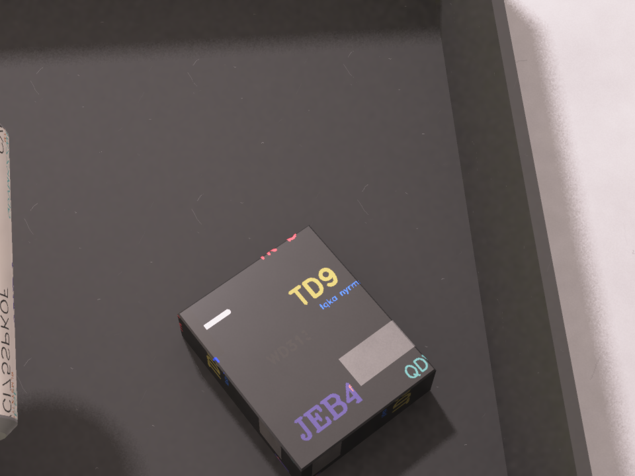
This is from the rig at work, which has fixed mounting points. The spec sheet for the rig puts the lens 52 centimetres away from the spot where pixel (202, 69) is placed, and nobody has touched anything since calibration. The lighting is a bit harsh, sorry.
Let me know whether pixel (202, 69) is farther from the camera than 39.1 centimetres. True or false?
True

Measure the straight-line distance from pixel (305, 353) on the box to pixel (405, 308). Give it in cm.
5.4

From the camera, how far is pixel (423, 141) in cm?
50.5

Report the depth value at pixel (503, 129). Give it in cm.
40.9

